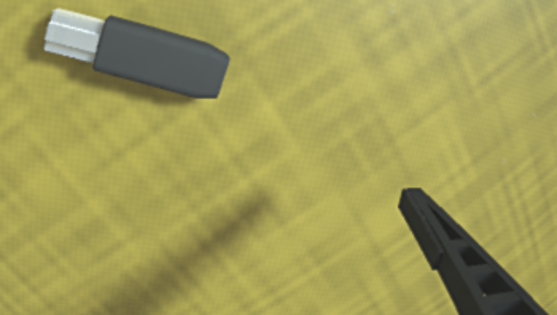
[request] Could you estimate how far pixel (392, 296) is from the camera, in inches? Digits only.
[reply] 7.9
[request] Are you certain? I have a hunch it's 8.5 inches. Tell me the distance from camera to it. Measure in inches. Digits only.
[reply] 7.9
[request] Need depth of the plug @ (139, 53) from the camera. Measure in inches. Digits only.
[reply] 5.1
